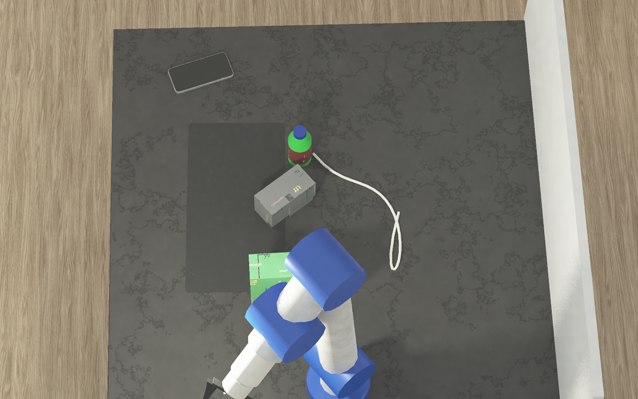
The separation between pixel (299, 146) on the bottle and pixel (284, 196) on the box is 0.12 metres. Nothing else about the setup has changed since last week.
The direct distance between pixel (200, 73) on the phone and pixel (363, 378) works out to 0.89 metres.
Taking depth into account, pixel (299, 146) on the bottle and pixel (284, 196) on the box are 0.12 metres apart.
